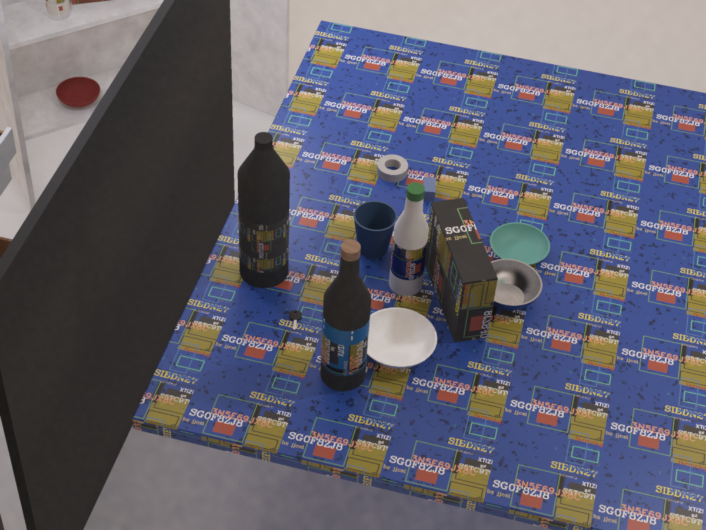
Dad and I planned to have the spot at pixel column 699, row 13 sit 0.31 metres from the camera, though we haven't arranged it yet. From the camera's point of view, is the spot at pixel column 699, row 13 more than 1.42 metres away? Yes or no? Yes
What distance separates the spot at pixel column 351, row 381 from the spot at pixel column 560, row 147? 0.77 metres
